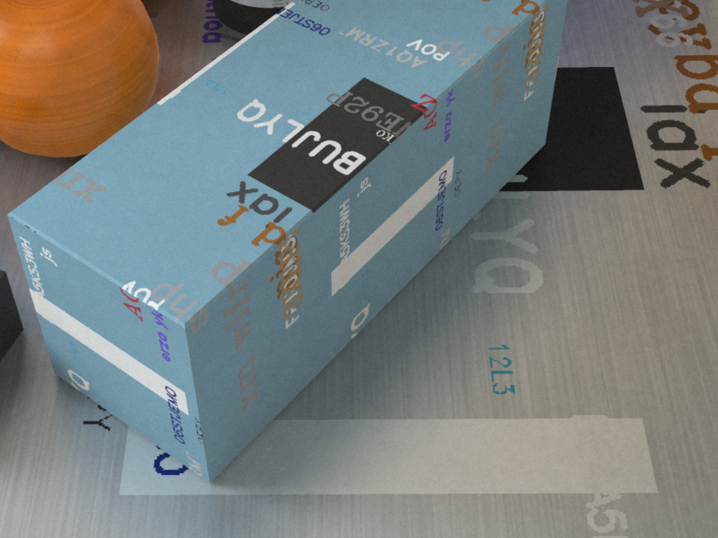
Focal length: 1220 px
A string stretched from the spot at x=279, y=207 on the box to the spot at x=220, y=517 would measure 0.093 metres.
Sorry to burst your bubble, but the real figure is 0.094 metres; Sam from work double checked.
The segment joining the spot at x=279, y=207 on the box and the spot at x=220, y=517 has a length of 0.094 metres.
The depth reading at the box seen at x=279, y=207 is 0.339 metres.
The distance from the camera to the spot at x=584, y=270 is 0.424 metres.
